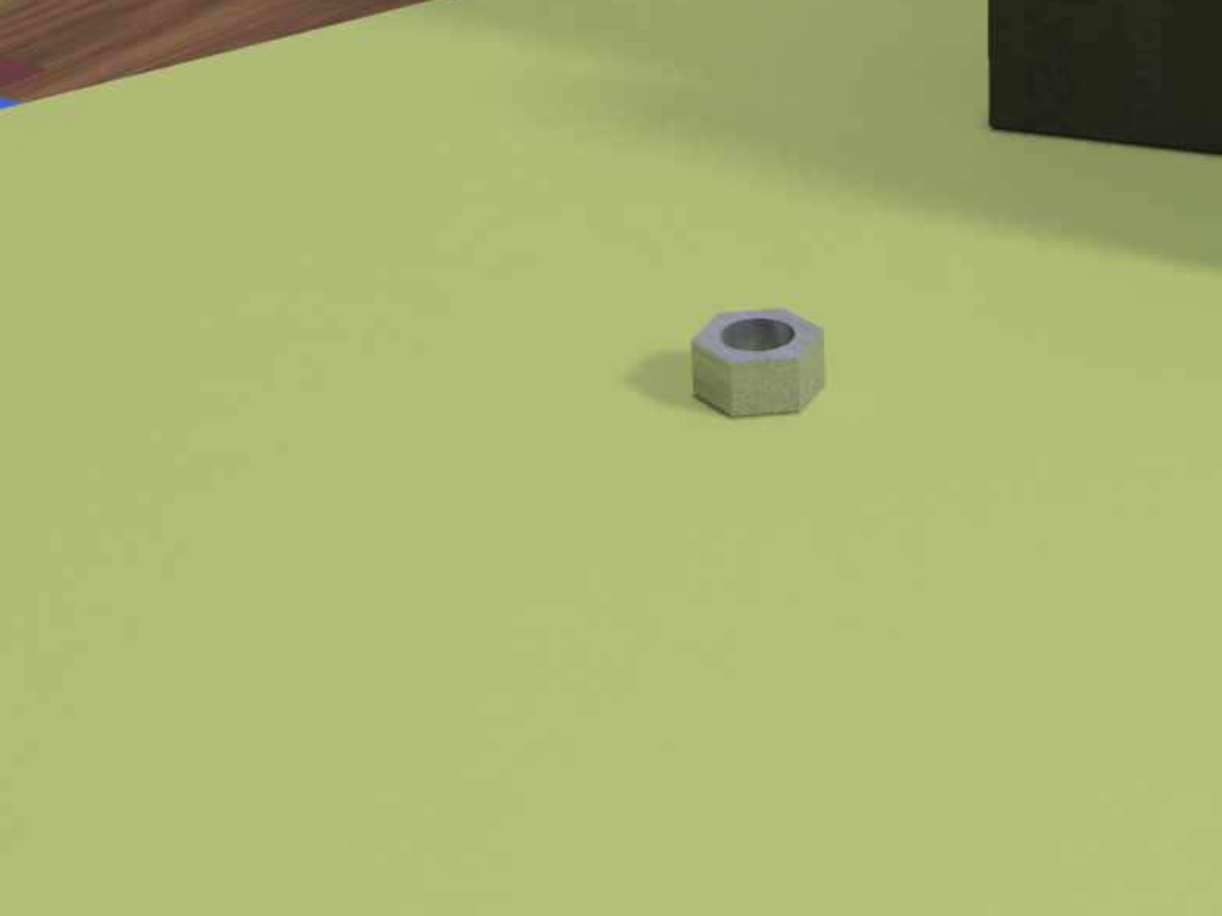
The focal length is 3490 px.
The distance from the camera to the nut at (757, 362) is 47.6 centimeters.
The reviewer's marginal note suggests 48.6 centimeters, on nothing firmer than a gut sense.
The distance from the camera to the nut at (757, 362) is 47.6 centimeters.
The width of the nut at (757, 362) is 1.8 centimeters.
